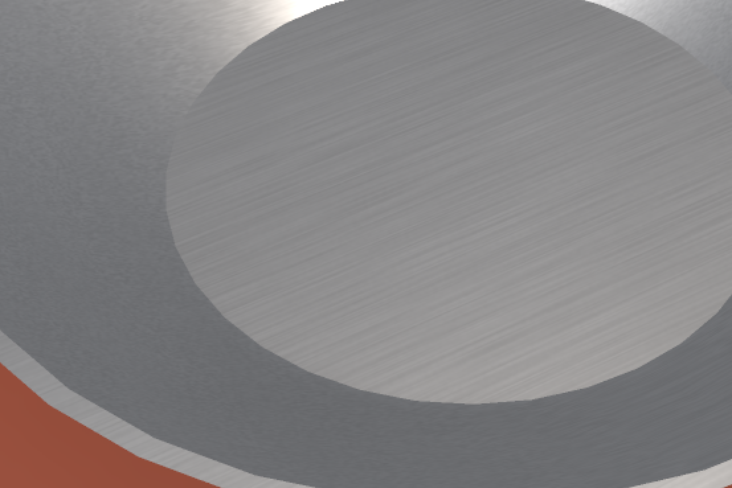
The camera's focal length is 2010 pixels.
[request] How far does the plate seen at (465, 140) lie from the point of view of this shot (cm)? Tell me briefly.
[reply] About 28.7 centimetres.
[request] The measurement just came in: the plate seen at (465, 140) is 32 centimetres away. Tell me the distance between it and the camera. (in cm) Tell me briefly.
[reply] 32 centimetres.
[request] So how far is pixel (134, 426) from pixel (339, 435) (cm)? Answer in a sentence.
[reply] I get 3 centimetres.
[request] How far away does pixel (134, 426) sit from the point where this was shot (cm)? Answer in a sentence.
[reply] It's 25.4 centimetres away.
